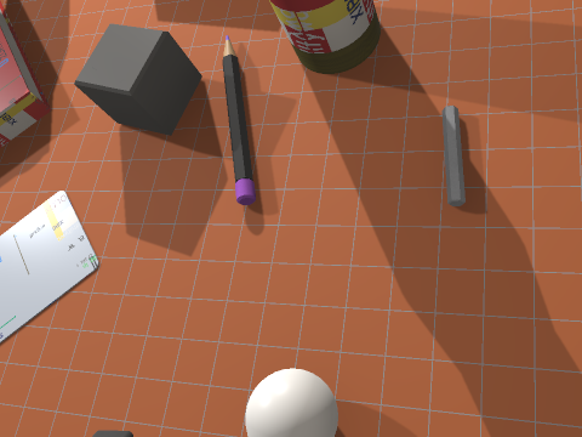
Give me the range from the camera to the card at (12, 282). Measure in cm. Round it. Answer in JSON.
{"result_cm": 28}
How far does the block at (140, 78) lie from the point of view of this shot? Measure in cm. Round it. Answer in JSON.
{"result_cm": 25}
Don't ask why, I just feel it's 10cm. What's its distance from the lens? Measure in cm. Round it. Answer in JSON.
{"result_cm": 25}
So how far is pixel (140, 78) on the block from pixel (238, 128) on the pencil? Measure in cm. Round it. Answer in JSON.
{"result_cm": 5}
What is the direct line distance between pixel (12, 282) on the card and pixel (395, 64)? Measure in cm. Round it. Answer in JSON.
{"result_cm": 21}
